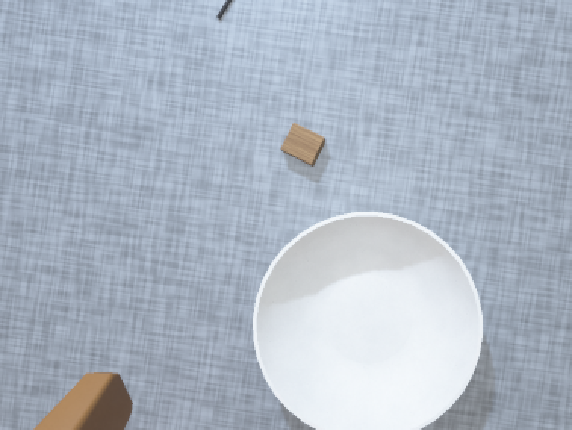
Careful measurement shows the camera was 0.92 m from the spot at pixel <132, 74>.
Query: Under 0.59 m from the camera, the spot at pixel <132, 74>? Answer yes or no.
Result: No
